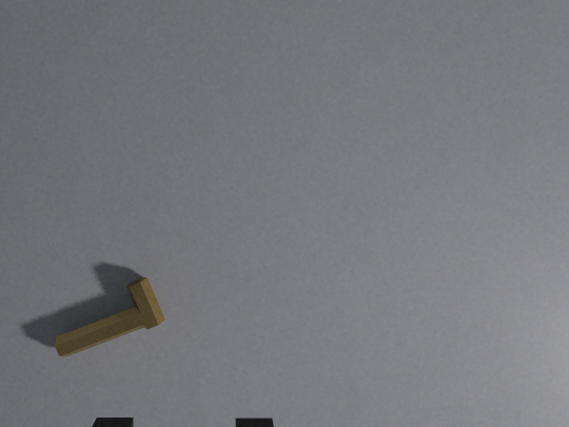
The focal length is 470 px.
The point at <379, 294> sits 174 millimeters from the camera.
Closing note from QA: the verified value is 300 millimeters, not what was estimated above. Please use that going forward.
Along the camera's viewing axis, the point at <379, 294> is 300 millimeters out.
